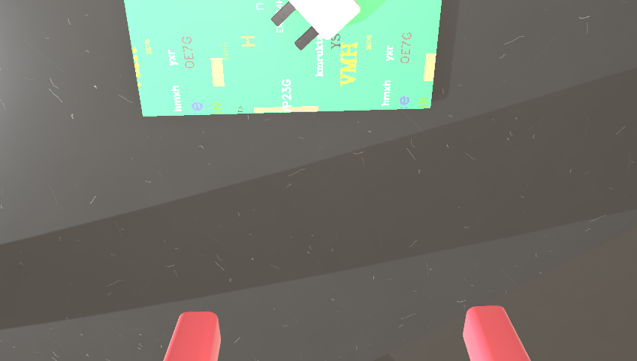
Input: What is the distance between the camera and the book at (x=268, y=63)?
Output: 40.1 cm
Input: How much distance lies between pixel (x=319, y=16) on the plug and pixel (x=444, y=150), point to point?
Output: 15.9 cm
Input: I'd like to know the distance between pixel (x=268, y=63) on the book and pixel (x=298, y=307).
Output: 23.6 cm
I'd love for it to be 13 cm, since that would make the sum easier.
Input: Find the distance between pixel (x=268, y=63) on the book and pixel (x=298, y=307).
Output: 23.6 cm
